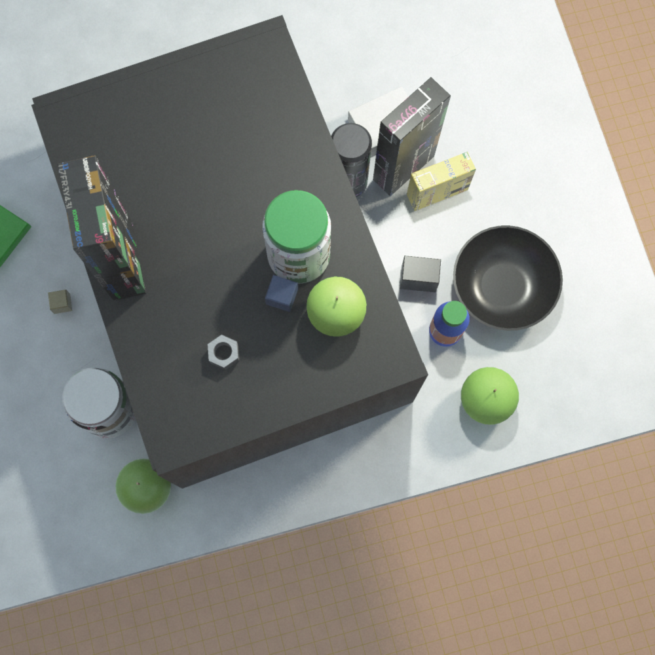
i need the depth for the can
123.4 cm
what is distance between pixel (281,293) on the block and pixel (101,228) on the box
23.2 cm
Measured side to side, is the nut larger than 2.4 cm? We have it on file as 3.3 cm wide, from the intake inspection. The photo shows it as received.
Yes
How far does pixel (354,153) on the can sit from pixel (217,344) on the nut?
31 cm
